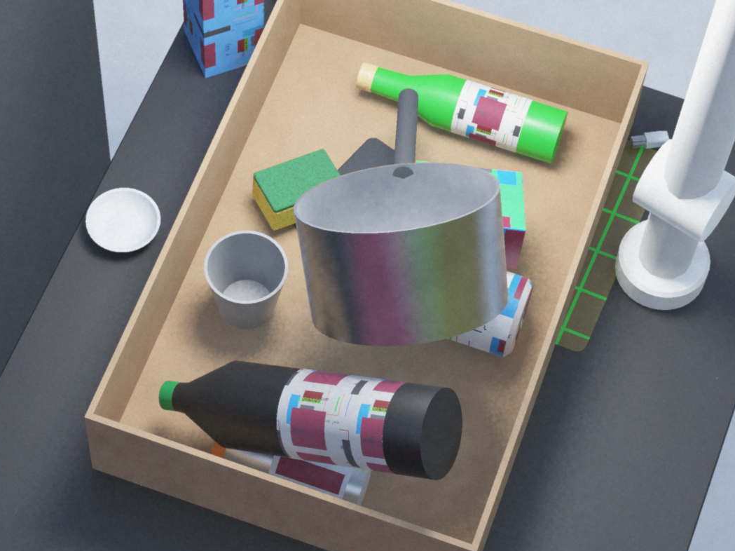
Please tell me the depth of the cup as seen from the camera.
234 centimetres.
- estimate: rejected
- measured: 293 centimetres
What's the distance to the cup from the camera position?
293 centimetres.
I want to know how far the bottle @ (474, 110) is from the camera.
300 centimetres.
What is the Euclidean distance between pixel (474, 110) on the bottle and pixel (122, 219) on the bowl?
50 centimetres.
